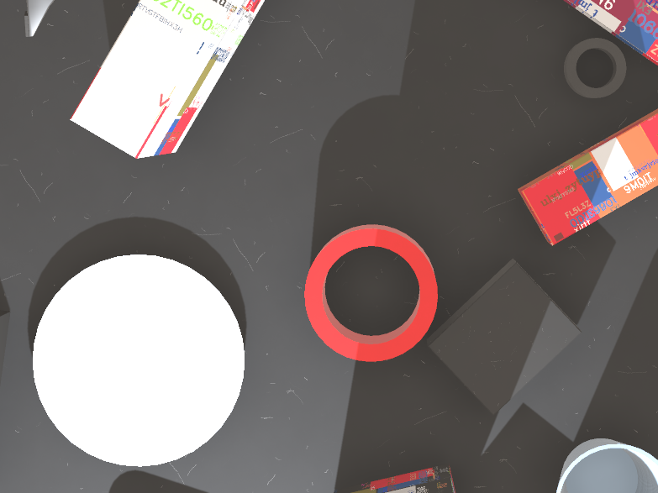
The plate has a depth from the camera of 4.2 feet.
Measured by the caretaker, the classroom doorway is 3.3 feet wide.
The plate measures 0.5 feet across.
